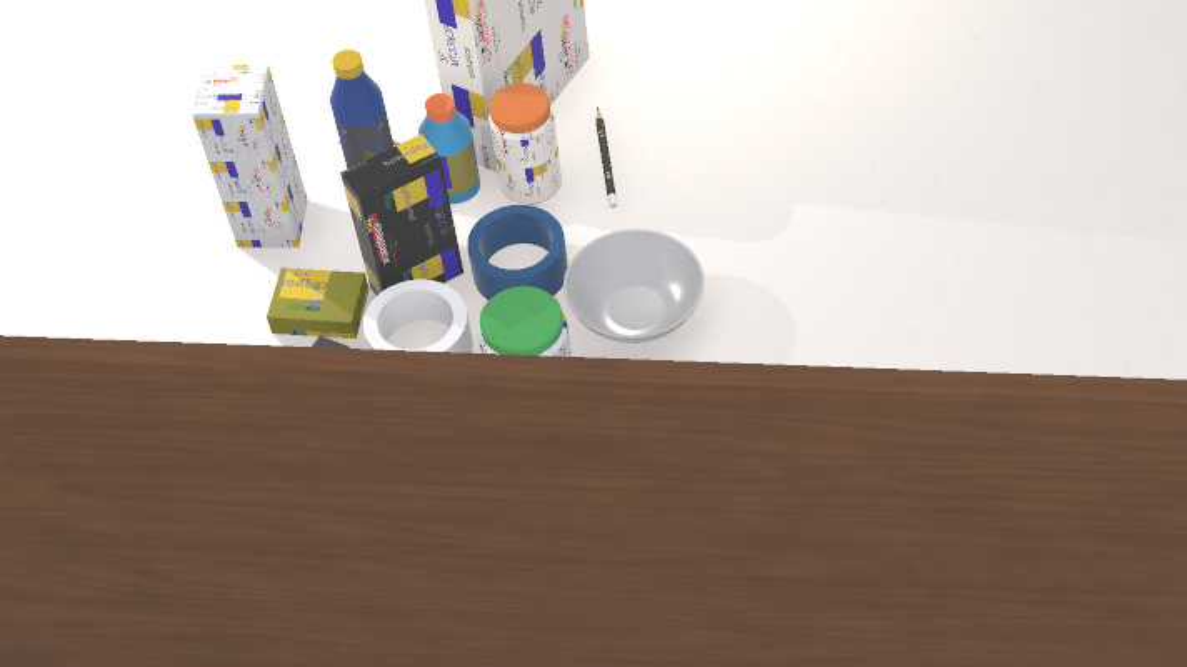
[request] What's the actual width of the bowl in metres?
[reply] 0.14
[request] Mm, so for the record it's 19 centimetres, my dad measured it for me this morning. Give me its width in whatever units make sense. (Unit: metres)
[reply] 0.19
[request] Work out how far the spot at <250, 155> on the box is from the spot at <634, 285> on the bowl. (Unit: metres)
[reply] 0.55
